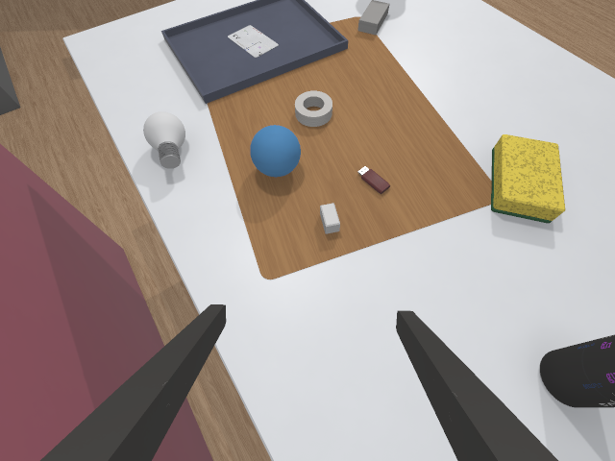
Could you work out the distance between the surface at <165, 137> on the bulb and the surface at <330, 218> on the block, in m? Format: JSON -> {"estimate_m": 0.246}
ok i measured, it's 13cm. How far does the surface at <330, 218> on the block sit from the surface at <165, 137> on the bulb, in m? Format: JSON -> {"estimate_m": 0.13}
